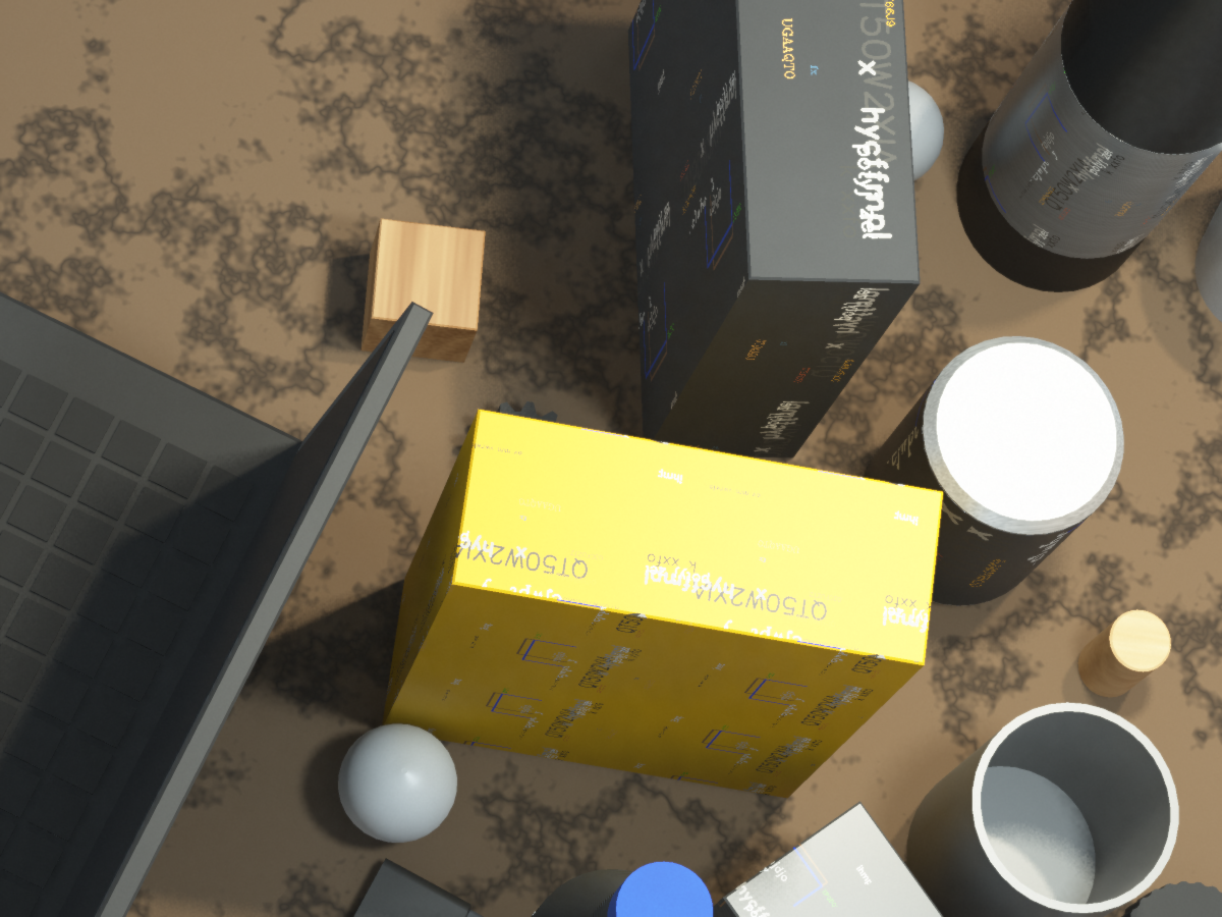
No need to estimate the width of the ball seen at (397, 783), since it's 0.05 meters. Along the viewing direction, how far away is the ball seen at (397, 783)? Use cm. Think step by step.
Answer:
Real size ≈ 5.0 cm (as stated)
Edges: (346, 757), (449, 809)
Size in pixels = sqrt((449 - 346)^2 + (809 - 757)^2) = 115 px
Focal length ≈ 3800 px
Distance = focal length * real size / size in pixels = 3800 * 5.0 / 115 = 165.2 cm
